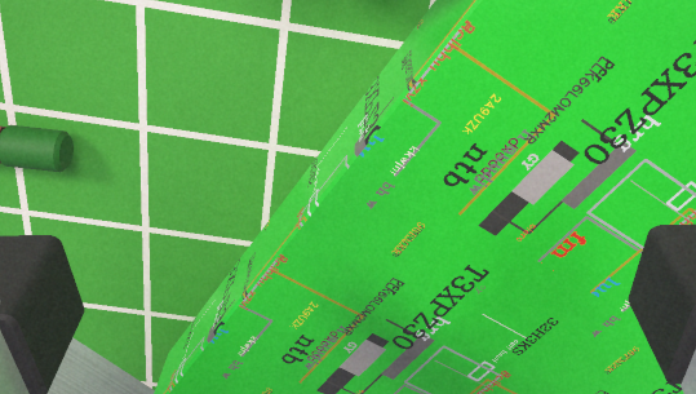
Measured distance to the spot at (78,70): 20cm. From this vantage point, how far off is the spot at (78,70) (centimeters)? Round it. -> 20cm.
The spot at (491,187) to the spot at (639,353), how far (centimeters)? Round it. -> About 8cm.
